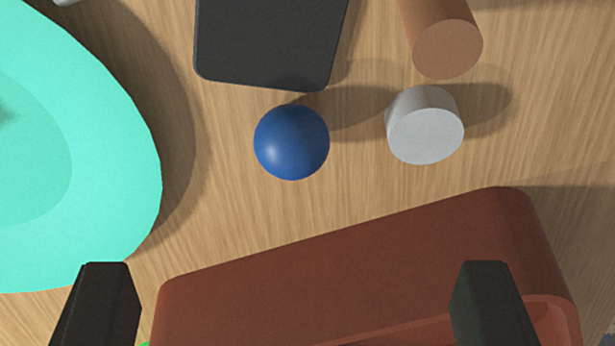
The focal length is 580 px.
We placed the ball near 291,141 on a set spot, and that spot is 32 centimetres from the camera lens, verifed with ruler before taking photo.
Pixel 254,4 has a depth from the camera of 29.5 centimetres.
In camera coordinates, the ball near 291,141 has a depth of 32 centimetres.
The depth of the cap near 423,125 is 33.7 centimetres.
